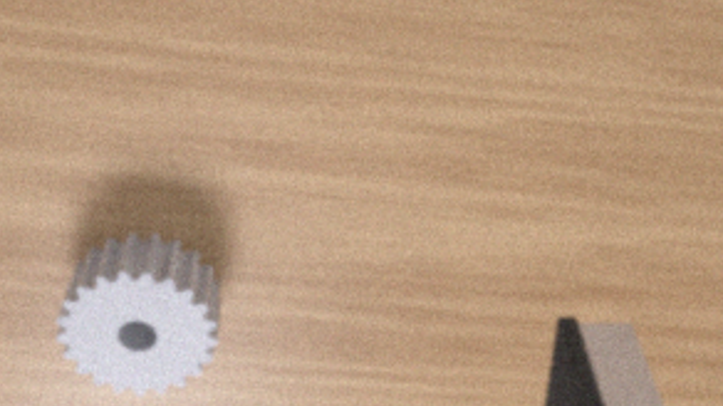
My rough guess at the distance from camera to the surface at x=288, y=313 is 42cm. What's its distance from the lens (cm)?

17 centimetres.

